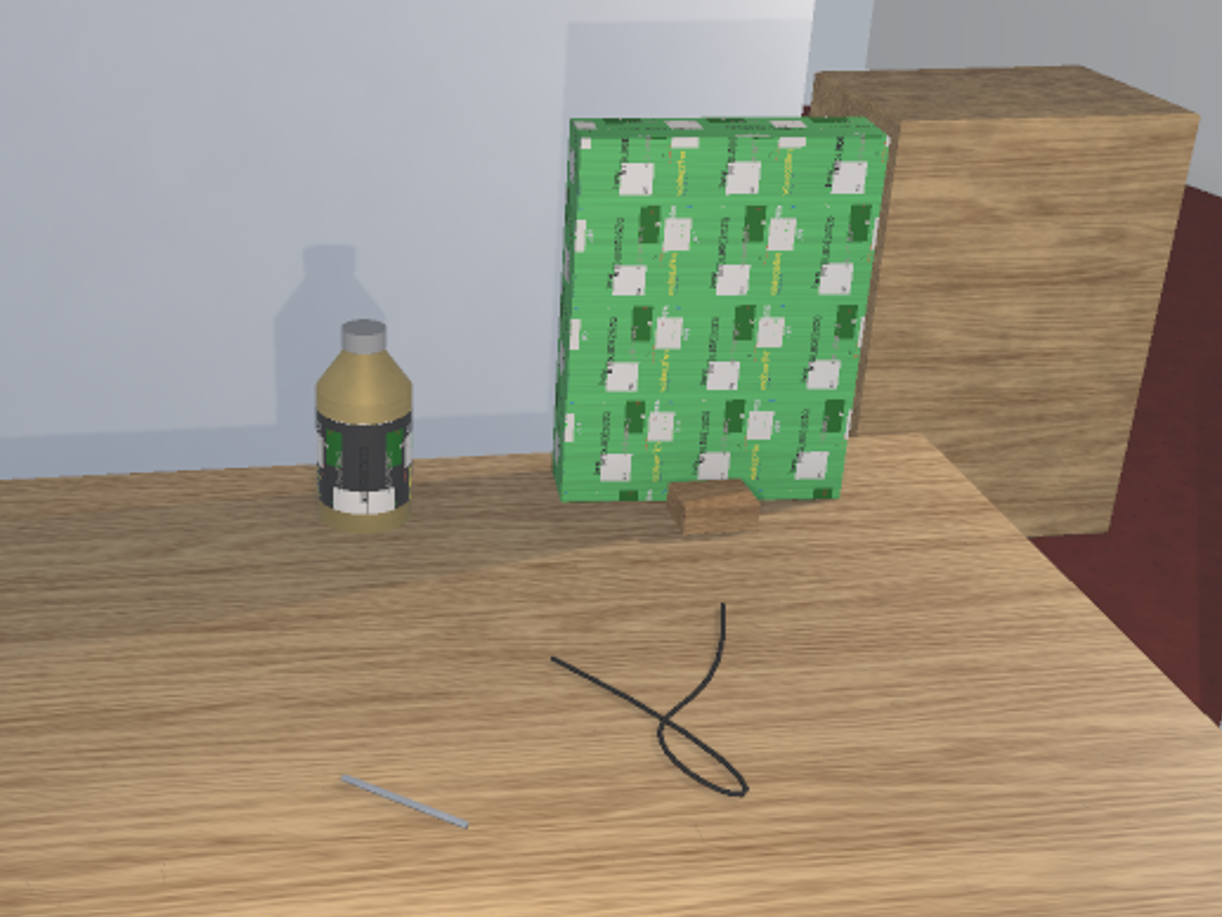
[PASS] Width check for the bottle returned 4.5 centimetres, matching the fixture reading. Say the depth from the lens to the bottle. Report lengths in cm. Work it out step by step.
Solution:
Physical span ≈ 4.5 cm, as given
Opposite edges: (317, 426), (410, 426)
Apparent span = 410 - 317 = 93 px
Focal length ≈ 1590 px
Depth = focal length × physical span / apparent span = 1590 × 4.5 / 93 = 76.9 cm
